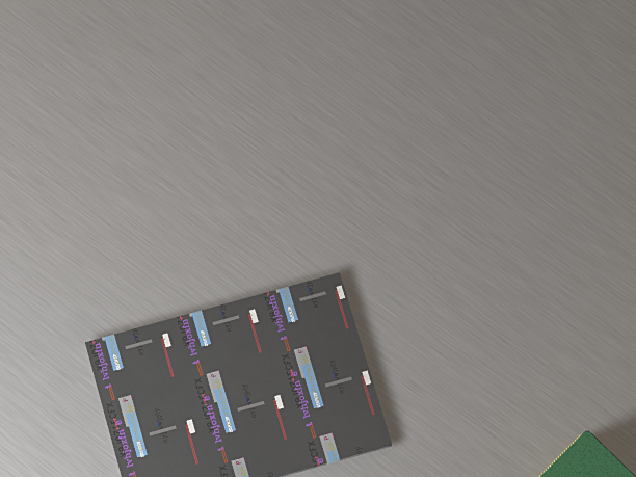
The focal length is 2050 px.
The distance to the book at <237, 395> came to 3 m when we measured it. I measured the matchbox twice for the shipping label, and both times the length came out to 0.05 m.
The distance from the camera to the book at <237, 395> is 3 m.
